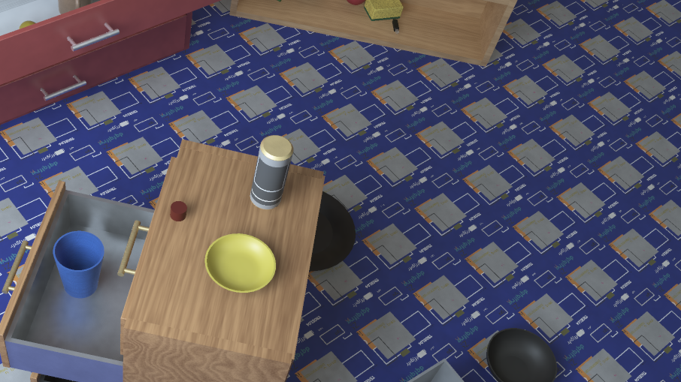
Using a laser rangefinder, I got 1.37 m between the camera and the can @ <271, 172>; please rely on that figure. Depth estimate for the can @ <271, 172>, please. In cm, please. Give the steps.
Depth = 137.0 cm (as stated)
Answer: 137.0 cm
